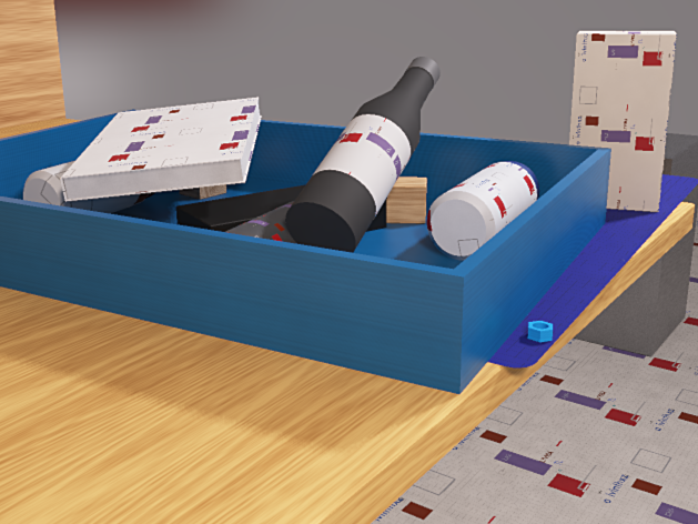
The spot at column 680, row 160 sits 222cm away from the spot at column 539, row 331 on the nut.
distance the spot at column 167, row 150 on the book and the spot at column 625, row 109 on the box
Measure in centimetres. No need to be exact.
46cm
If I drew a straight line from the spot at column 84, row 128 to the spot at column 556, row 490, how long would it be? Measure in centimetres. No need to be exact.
149cm
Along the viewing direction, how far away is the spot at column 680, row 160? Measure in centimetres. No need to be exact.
260cm
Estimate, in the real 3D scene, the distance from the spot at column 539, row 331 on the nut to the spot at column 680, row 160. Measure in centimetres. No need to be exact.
222cm
